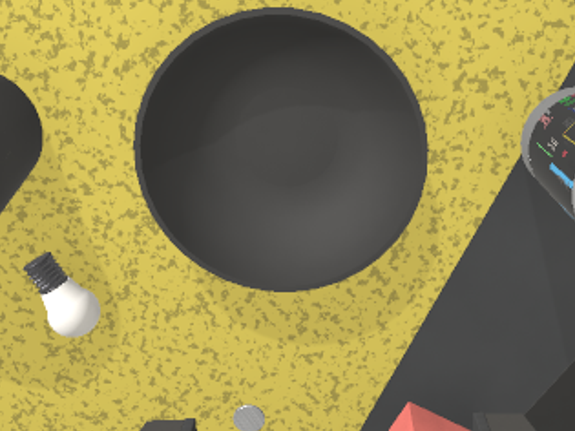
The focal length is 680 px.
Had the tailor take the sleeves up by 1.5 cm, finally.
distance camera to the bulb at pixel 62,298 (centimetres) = 36.7
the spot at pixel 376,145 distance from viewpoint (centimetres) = 33.8
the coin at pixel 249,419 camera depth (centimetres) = 41.2
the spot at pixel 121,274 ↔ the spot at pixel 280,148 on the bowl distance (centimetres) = 11.7
